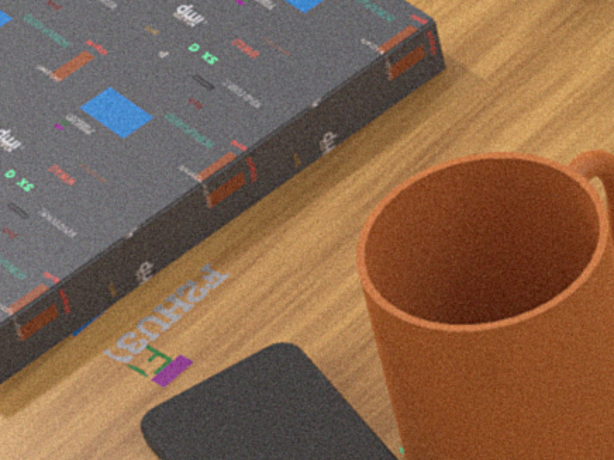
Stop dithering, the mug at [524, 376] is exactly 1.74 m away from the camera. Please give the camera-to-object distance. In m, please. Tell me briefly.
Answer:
1.74 m from the camera.
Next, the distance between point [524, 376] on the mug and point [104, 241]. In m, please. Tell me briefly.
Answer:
Straight line: 0.23 m.
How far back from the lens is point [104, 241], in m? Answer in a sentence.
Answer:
The camera is 1.9 m from point [104, 241].
